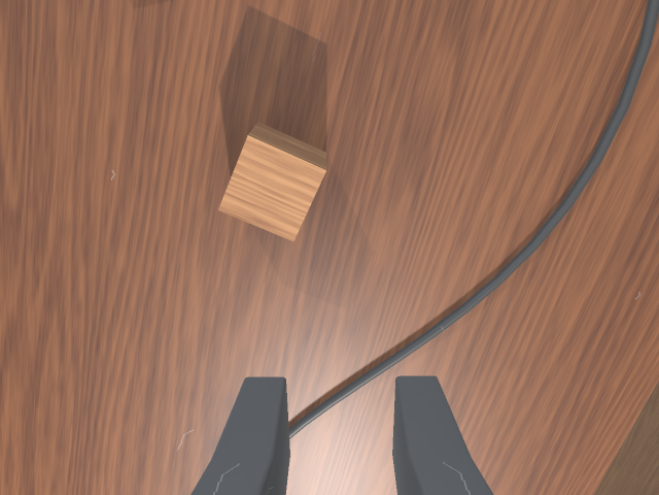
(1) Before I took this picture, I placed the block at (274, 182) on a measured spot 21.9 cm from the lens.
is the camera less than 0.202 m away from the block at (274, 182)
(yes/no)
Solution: No
